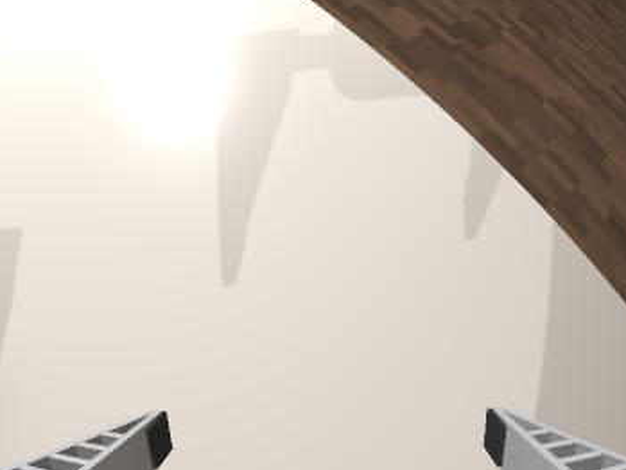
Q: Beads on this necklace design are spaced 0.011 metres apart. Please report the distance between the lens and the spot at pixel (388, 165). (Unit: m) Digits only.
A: 0.23
